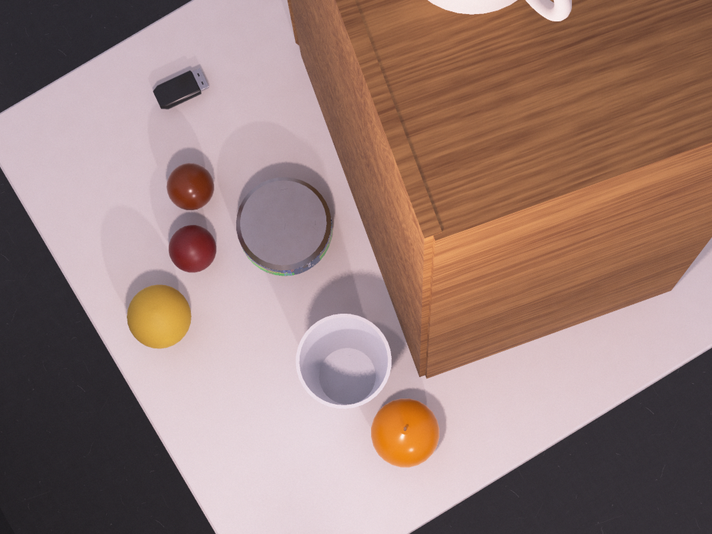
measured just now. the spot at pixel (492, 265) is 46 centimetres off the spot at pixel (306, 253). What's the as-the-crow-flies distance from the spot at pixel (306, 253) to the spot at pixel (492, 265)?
46 centimetres
